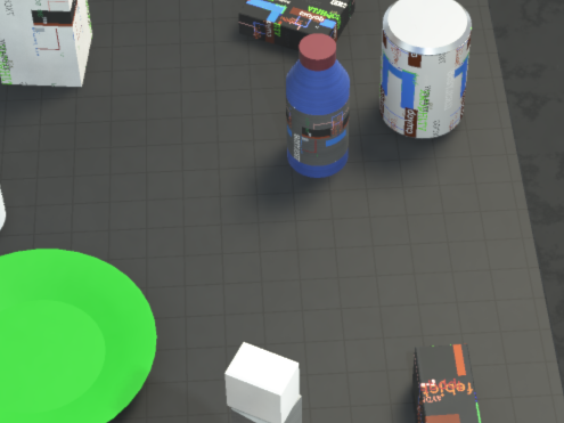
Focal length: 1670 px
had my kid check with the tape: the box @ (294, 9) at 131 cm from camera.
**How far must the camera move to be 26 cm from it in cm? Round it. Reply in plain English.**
That comes to 105 cm.

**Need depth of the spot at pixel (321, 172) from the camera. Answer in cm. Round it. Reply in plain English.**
The distance between the lens and the spot at pixel (321, 172) is 122 cm.

